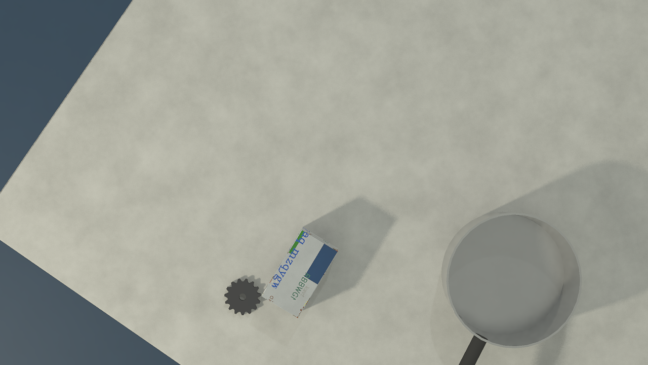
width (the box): 0.06 m
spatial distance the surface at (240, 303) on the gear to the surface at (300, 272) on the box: 0.13 m
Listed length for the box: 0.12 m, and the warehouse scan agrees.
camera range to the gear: 2.03 m
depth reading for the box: 1.96 m
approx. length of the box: 0.12 m
